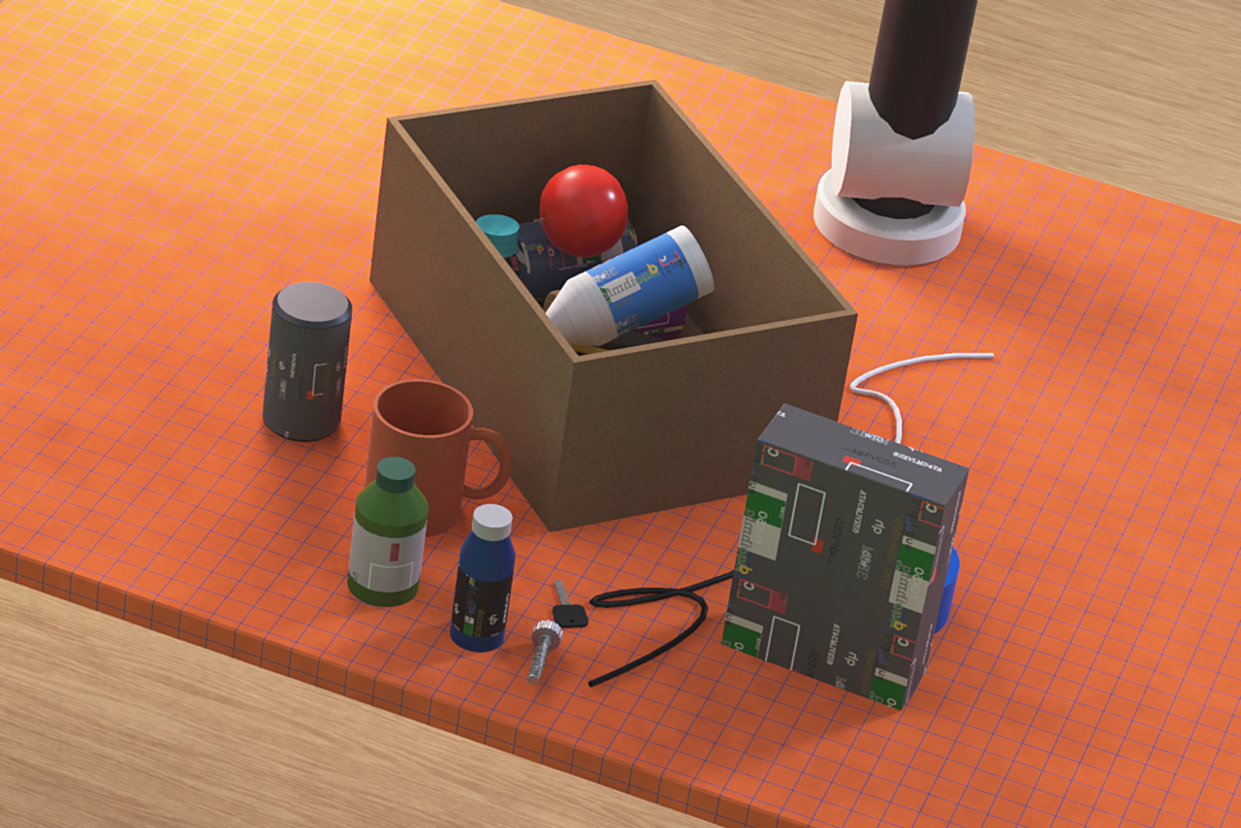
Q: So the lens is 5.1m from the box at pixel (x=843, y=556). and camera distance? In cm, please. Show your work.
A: Depth = 510.0 cm (your figure)
So the depth is 510.0 cm.
